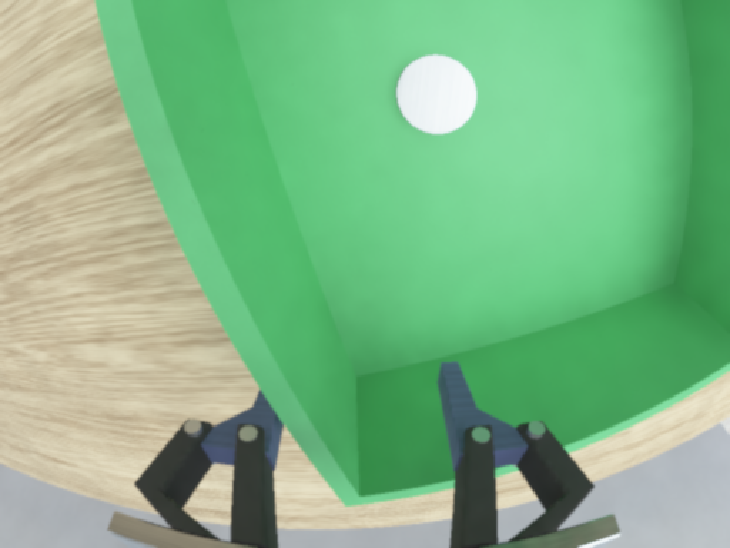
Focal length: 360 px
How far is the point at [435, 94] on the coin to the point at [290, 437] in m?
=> About 0.18m.
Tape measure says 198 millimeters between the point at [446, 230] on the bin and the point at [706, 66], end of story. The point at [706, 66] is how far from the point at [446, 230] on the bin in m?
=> 0.198m.
